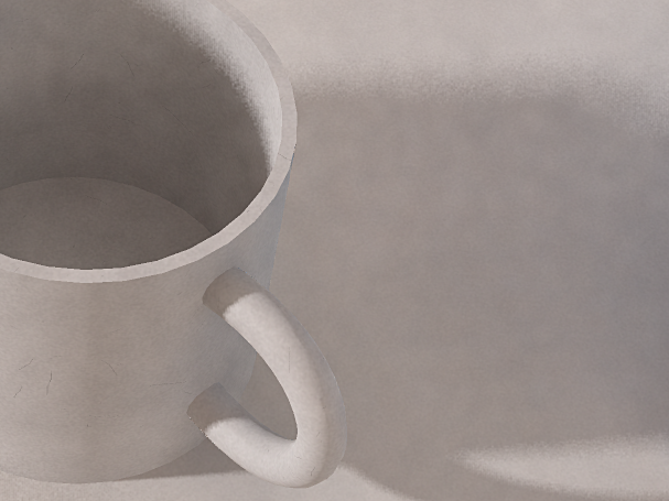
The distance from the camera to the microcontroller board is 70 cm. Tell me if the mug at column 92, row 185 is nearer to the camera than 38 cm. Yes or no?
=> no
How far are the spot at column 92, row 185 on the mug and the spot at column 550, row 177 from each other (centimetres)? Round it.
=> Around 12 cm, point to point.
